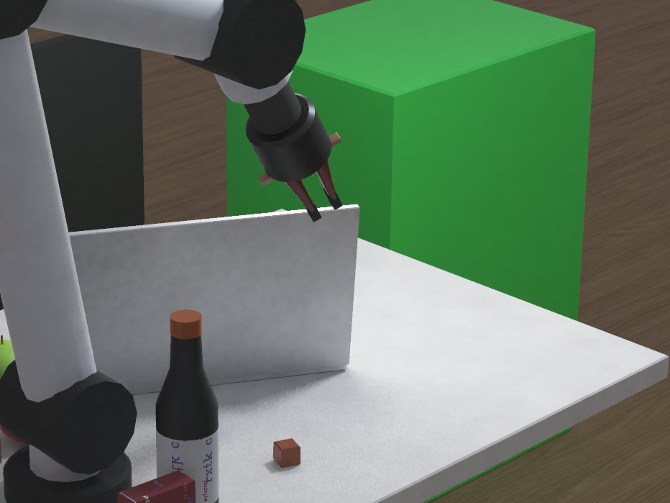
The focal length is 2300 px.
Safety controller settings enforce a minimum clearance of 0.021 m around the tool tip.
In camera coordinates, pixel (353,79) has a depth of 3.32 m.
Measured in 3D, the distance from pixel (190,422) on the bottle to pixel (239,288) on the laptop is 0.34 m.
